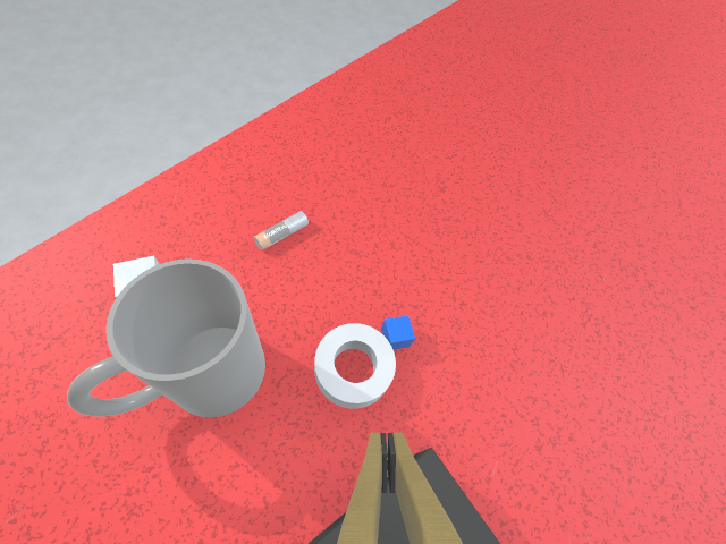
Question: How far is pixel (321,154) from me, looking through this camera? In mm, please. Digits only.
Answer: 415

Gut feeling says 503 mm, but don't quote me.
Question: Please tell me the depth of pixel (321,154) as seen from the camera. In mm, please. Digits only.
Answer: 415

